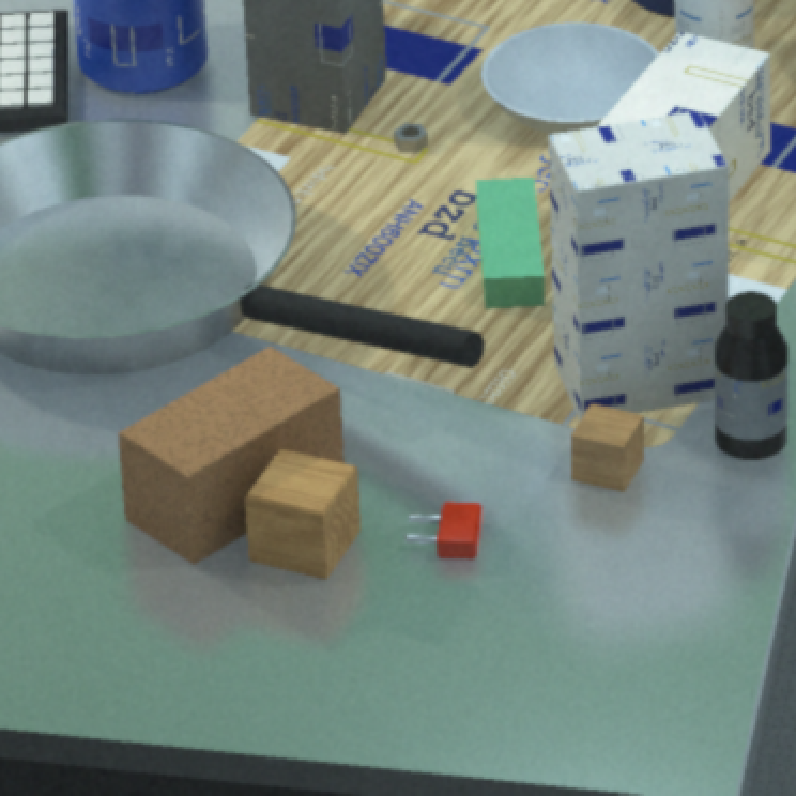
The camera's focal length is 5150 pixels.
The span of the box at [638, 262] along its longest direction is 18 centimeters.
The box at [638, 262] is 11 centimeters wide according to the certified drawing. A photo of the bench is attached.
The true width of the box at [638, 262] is 11 centimeters.
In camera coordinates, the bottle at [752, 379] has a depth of 315 centimeters.
